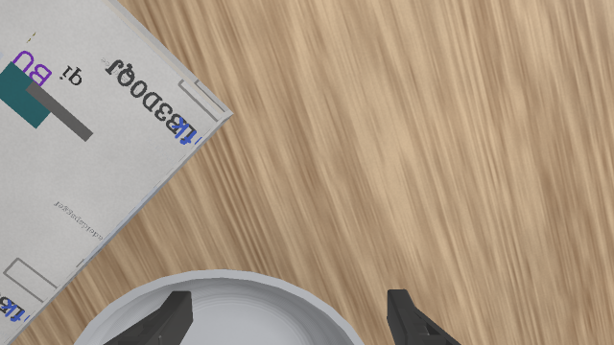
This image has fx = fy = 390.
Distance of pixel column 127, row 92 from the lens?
11.6 cm
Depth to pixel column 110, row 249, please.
15 cm
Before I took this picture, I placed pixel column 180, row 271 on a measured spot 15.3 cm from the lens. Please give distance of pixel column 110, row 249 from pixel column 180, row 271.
2.8 cm
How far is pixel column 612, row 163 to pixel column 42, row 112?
20.1 cm
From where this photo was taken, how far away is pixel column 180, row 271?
15.3 cm
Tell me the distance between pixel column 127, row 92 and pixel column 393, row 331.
11.1 cm
